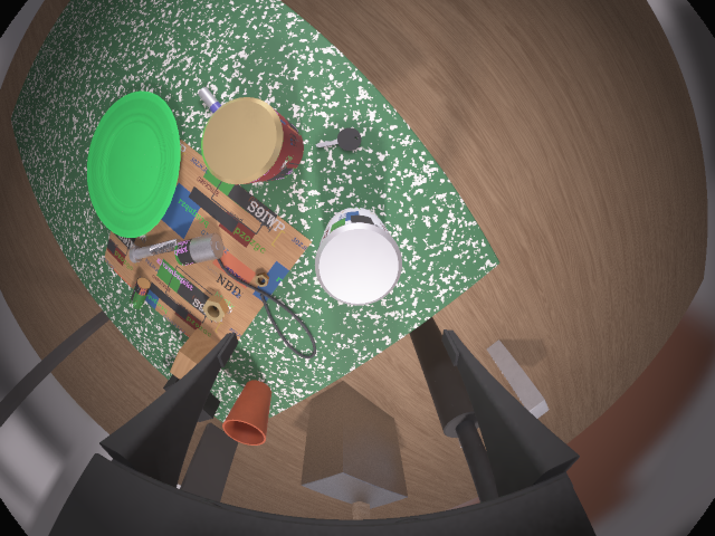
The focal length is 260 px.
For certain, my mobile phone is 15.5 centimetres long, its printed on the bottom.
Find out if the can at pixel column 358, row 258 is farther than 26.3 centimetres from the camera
no
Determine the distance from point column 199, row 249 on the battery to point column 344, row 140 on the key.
I'd say 21.7 centimetres.
